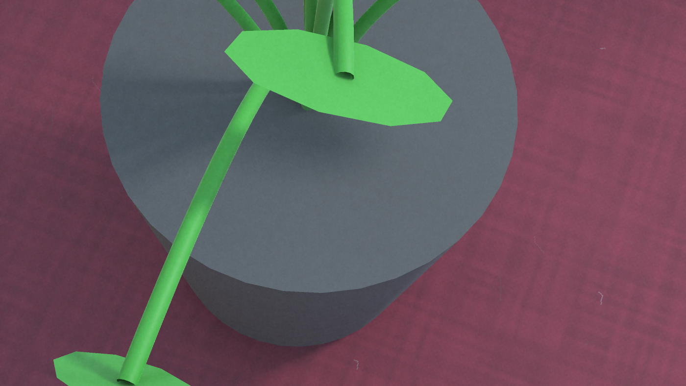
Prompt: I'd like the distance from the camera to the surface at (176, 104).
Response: approx. 416 mm

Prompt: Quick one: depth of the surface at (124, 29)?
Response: approx. 425 mm

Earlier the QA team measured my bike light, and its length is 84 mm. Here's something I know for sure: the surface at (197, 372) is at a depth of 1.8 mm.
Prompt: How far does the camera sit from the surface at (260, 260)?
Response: approx. 399 mm

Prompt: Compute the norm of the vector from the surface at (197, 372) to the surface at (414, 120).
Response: approx. 256 mm

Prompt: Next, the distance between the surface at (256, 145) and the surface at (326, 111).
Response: approx. 159 mm

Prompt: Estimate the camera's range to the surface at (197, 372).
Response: Roughly 501 mm. The 1.8 mm figure must have the wrong number or unit.

